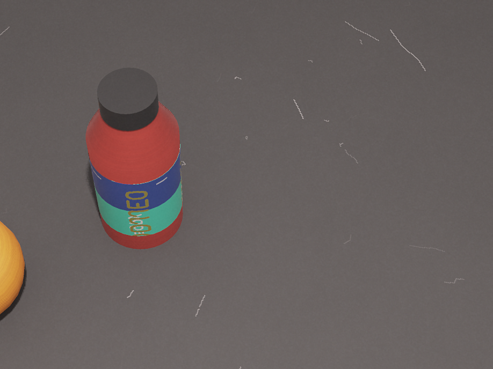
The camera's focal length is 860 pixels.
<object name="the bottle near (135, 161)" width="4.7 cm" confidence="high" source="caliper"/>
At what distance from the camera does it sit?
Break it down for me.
True span ≈ 4.7 cm (your figure)
Endpoints: (90, 161), (180, 155)
Span in the image = √((180 - 90)² + (161 - 155)²) = 90 px
Distance = focal length × true span / span in the image = 860 × 4.7 / 90 = 44.9 cm
